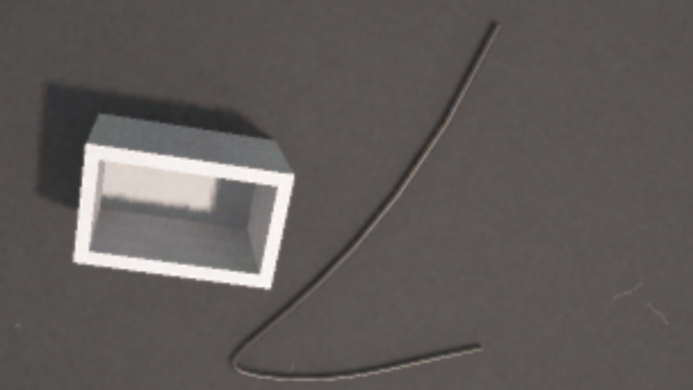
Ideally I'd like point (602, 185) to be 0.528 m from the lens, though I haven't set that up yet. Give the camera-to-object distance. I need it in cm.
That's 52.9 centimetres.
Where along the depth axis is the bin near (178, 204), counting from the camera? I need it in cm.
I'd say 46.9 centimetres.
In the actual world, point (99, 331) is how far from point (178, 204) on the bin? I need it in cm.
That's roughly 10.4 centimetres.
